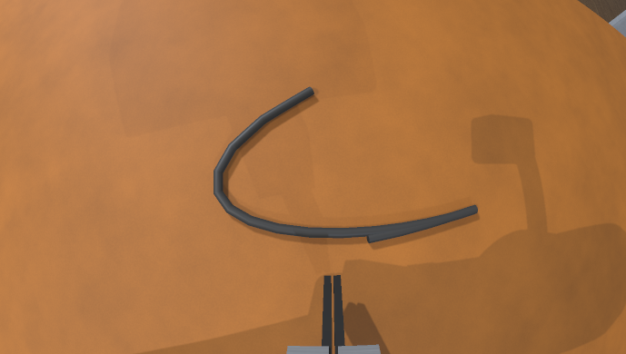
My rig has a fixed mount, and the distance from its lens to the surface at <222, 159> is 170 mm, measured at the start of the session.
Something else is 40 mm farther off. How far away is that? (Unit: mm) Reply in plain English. That comes to 210 mm.
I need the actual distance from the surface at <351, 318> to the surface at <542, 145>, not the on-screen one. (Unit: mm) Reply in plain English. 191 mm
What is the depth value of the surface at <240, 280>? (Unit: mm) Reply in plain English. 162 mm from the camera.
